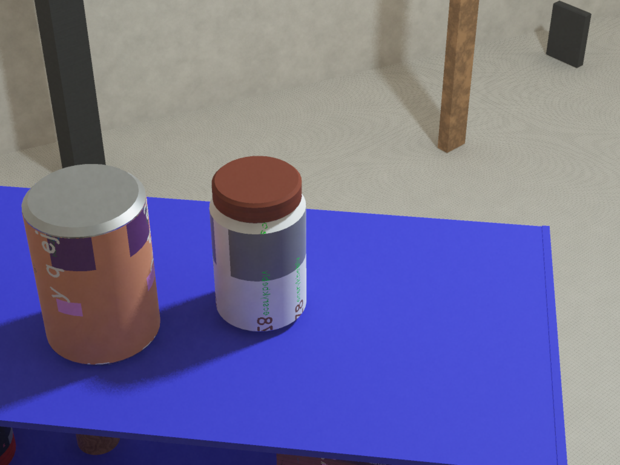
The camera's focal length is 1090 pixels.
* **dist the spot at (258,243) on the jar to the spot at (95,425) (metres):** 0.147
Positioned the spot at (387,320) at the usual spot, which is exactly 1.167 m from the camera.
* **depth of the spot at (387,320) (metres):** 1.167
